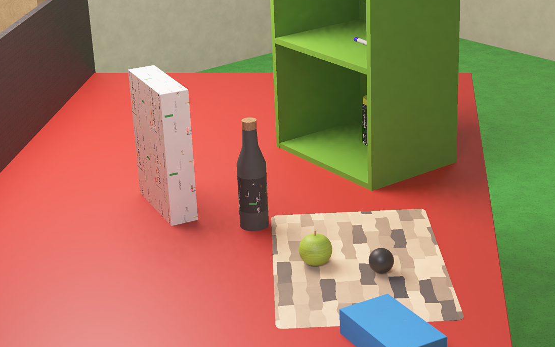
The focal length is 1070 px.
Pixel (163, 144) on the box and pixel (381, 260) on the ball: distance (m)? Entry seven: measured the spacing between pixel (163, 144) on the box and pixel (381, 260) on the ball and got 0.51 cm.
It looks closer to 0.51 meters, so I'd double-check that 0.51 cm.
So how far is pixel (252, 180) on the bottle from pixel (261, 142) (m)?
About 0.52 meters, straight-line.
